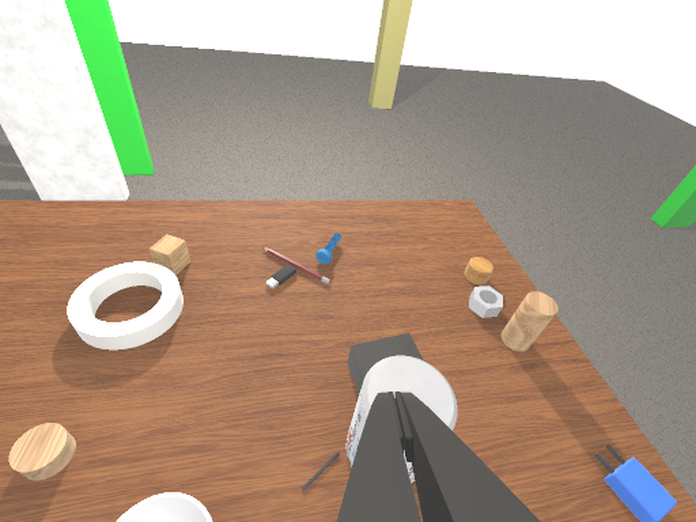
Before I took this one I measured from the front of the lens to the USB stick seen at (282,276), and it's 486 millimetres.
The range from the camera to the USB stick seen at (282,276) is 486 millimetres.
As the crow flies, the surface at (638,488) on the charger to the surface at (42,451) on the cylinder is 518 millimetres.
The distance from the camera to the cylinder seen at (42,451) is 296 millimetres.
